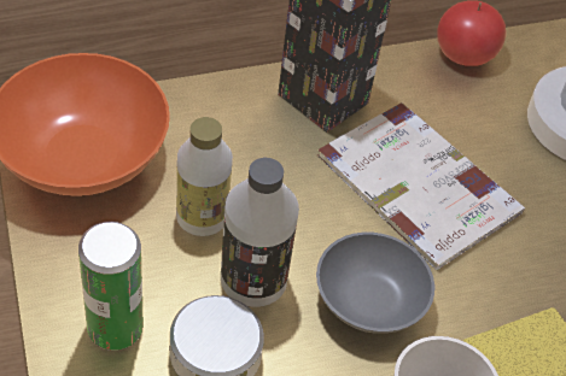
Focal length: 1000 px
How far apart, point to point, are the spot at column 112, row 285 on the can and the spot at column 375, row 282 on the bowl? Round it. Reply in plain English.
Around 11in.

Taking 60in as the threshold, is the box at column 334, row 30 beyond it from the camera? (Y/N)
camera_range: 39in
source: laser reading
N

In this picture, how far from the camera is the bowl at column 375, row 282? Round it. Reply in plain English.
38in from the camera.

